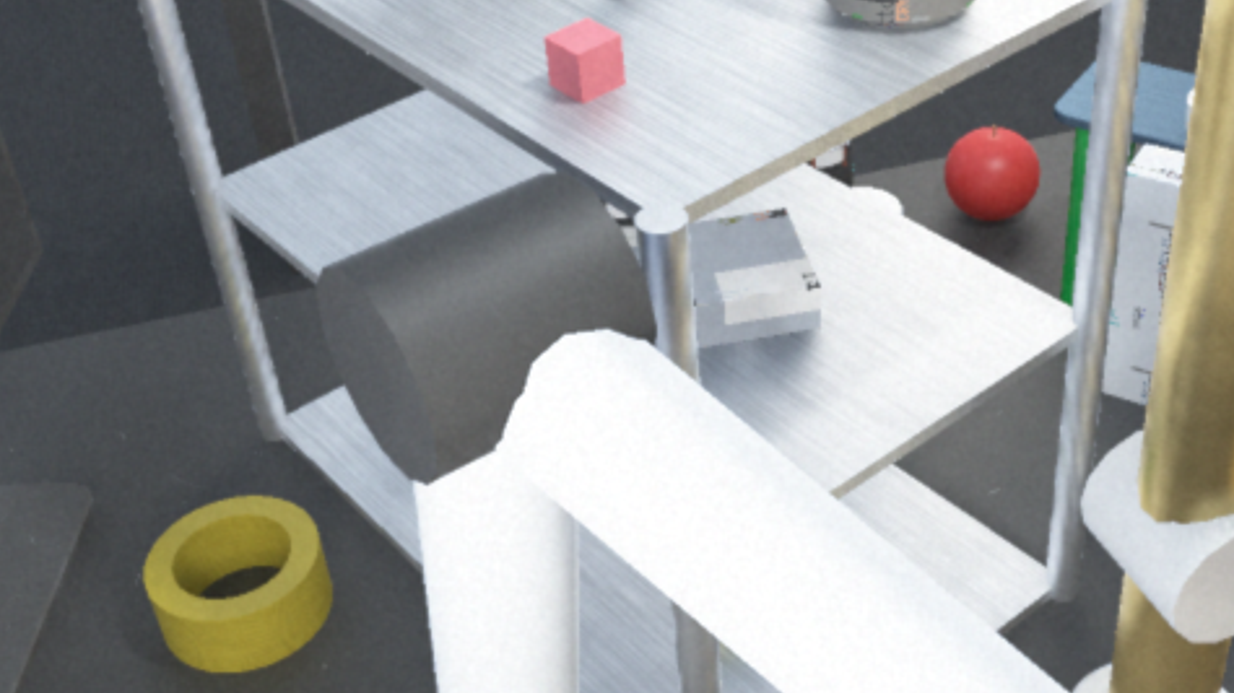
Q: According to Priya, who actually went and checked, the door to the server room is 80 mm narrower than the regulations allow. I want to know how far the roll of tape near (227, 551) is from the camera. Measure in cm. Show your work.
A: Actual size: about 10.7 cm
Edge pixels: (154, 612), (322, 556)
Size in pixels = sqrt((322 - 154)^2 + (612 - 556)^2) = 177 px
Focal length: about 1680 px
Distance = focal length * actual size / size in pixels = 1680 * 10.7 / 177 = 101.6 cm
